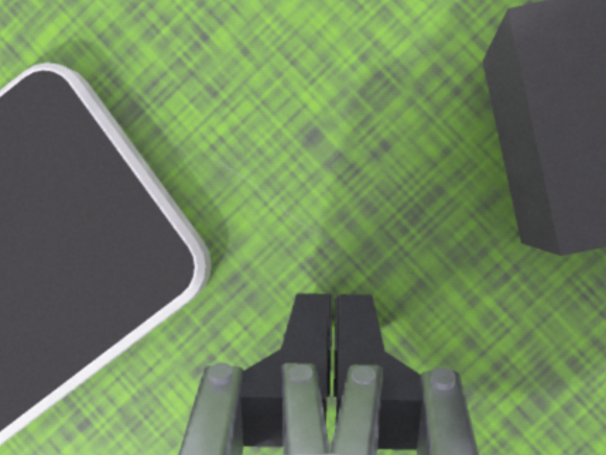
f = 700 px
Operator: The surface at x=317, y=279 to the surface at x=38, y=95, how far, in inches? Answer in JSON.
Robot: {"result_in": 3.1}
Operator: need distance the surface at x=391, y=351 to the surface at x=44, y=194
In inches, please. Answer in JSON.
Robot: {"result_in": 3.6}
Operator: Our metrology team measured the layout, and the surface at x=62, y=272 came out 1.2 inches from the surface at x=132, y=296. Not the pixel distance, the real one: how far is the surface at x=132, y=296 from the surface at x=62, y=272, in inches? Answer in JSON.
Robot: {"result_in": 1.2}
